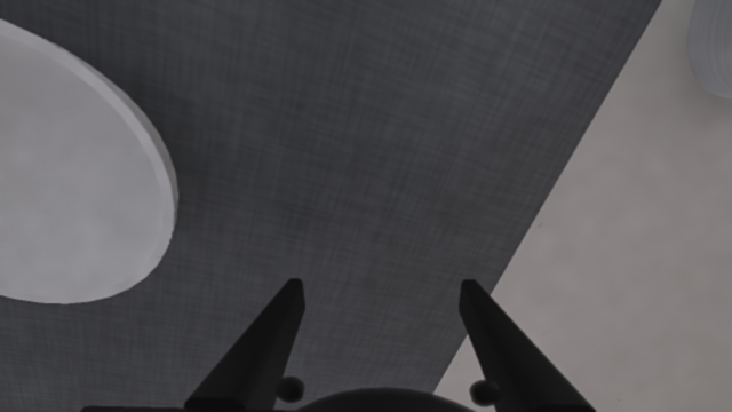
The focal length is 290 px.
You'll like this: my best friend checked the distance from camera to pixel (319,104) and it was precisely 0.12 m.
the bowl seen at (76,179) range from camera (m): 0.119
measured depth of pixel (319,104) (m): 0.12
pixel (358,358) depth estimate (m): 0.181
